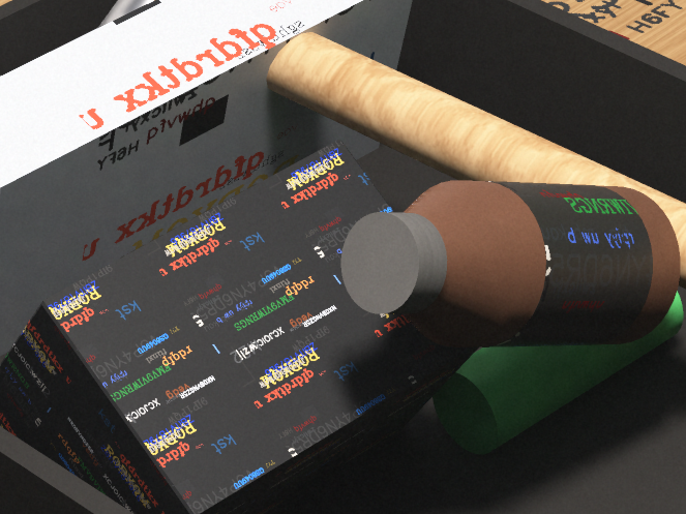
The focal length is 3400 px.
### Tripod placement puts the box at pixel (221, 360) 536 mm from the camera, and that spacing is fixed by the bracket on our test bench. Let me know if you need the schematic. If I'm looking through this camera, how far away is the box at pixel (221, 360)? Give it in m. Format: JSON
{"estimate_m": 0.536}

